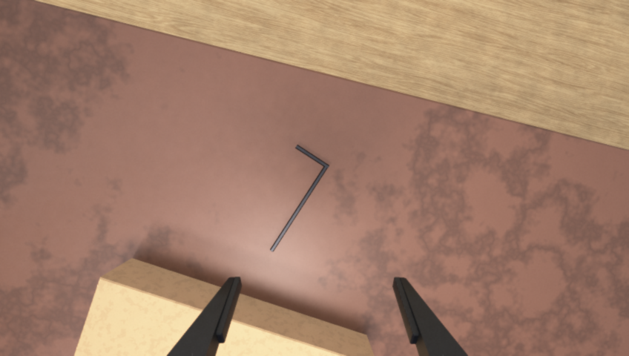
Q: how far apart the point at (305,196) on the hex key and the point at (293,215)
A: 1.8 centimetres
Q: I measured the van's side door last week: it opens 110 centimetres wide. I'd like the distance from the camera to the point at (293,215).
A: 20.2 centimetres
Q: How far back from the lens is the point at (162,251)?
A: 20.2 centimetres
